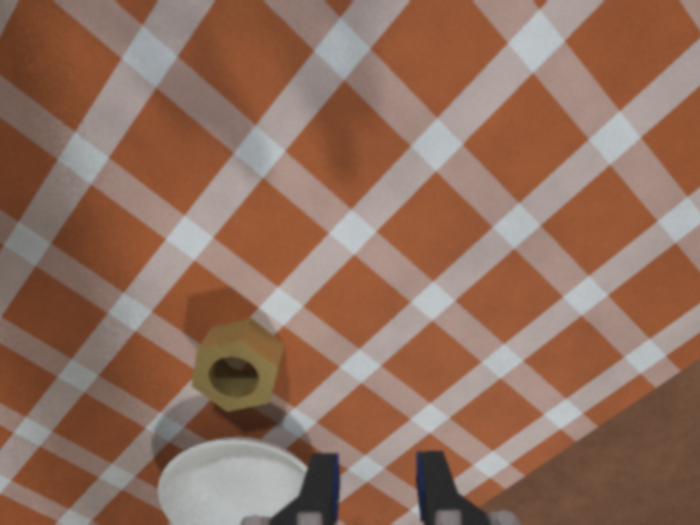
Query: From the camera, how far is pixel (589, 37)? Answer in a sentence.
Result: The distance from the camera to pixel (589, 37) is 16.3 centimeters.
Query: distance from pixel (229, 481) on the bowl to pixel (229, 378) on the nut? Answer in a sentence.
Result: Measured in 3D, the distance from pixel (229, 481) on the bowl to pixel (229, 378) on the nut is 8.3 centimeters.
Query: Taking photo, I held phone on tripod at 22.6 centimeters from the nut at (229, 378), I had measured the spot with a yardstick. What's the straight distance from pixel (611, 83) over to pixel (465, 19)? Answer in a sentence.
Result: Pixel (611, 83) and pixel (465, 19) are 6.6 centimeters apart.
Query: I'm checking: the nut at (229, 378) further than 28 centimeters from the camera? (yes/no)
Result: No.
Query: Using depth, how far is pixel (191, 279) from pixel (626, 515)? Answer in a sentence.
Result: Measured point to point, pixel (191, 279) and pixel (626, 515) are 195.8 centimeters apart.
